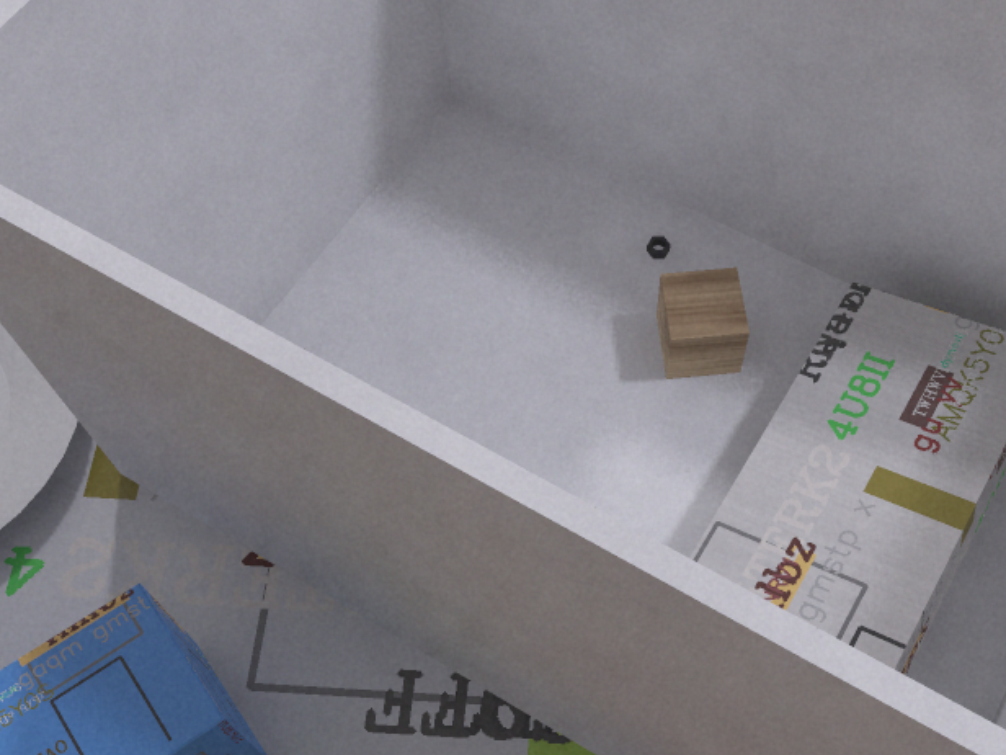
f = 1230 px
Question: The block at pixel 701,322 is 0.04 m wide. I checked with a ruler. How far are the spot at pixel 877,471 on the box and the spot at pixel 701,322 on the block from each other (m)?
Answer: 0.108 m

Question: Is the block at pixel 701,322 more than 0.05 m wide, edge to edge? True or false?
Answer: false

